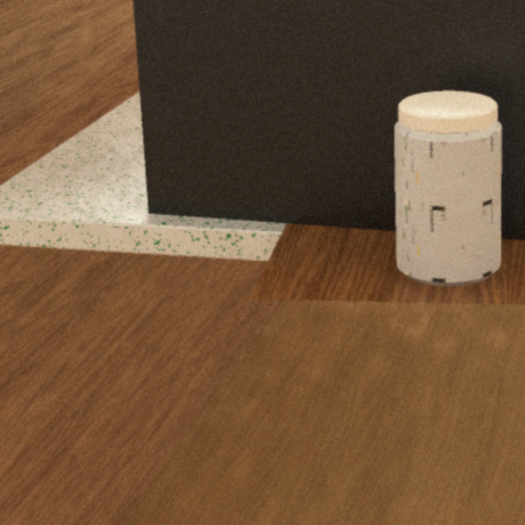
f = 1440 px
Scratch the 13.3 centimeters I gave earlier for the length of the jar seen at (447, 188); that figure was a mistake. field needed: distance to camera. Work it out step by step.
True span: about 16.0 cm
Edges: (448, 92), (448, 285)
Apparent span = 285 - 92 = 193 px
Depth = focal length * true span / apparent span = 1440 * 16.0 / 193 = 119.4 cm
